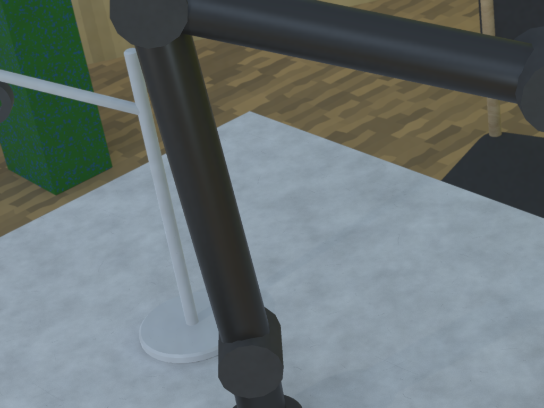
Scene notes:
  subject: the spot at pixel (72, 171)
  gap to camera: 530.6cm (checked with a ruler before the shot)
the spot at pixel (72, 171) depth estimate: 530.6cm
